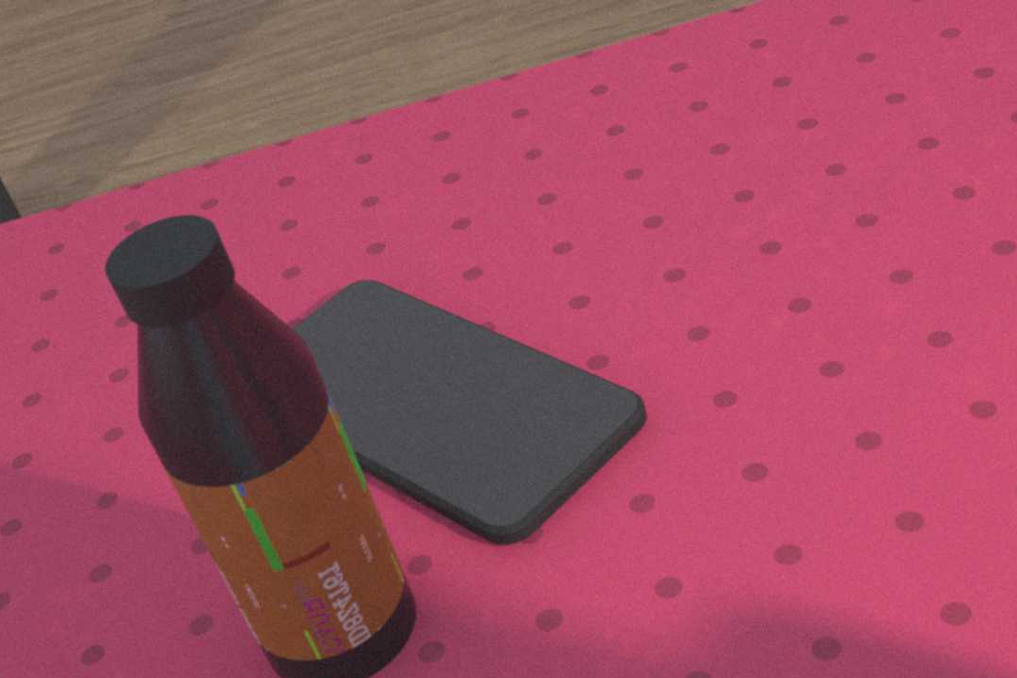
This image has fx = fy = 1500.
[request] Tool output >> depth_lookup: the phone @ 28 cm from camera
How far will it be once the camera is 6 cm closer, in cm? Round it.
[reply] Going by the figure you gave, it's 22 cm.
